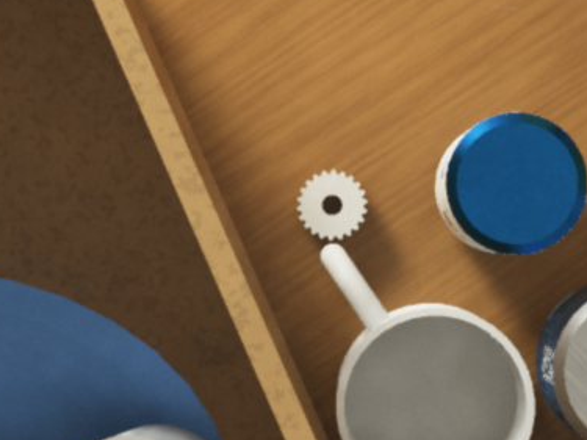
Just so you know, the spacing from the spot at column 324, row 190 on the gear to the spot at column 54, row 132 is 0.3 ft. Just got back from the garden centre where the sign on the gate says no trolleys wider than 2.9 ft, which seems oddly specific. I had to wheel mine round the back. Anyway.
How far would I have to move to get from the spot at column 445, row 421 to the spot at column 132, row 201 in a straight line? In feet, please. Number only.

0.4

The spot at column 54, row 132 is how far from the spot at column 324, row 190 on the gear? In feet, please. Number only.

0.3

